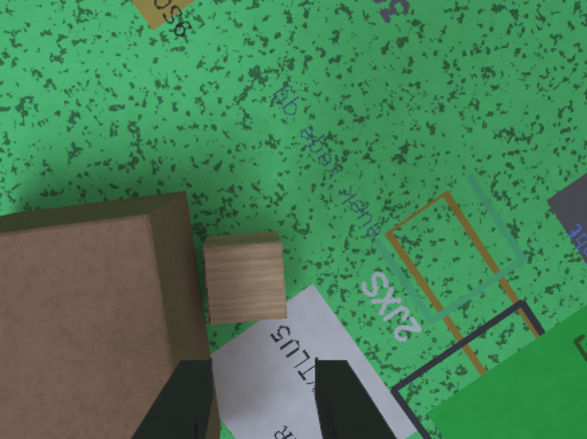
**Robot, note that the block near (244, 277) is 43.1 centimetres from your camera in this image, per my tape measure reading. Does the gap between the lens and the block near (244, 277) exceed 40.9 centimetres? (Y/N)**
Y

